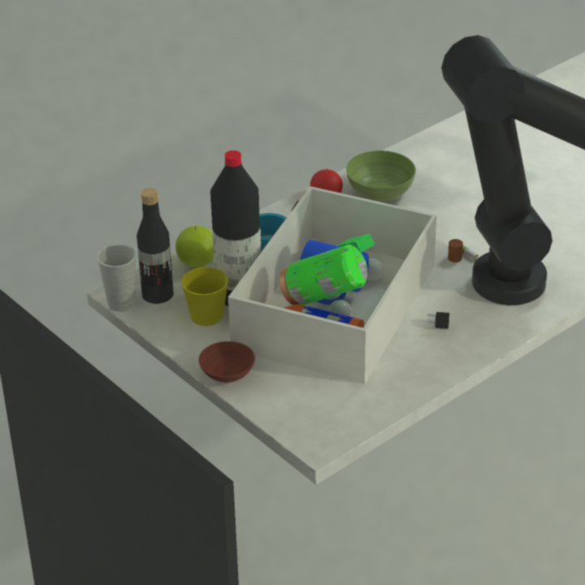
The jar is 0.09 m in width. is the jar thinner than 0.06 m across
no
